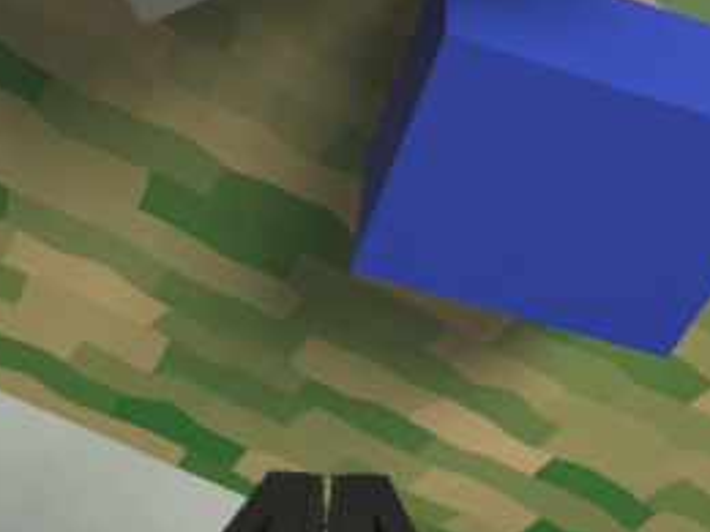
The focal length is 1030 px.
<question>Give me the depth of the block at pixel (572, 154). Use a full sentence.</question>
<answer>The block at pixel (572, 154) has a depth from the camera of 142mm.</answer>
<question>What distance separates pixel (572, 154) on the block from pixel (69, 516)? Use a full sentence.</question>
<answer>The vector from pixel (572, 154) on the block to pixel (69, 516) has a length of 175mm.</answer>
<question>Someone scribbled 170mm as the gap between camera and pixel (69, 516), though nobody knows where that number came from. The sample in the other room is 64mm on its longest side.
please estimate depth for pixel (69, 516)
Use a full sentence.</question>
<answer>Along the camera's viewing axis, pixel (69, 516) is 263mm out.</answer>
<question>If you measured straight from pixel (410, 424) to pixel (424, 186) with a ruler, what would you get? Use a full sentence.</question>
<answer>The straight-line distance between pixel (410, 424) and pixel (424, 186) is 93mm.</answer>
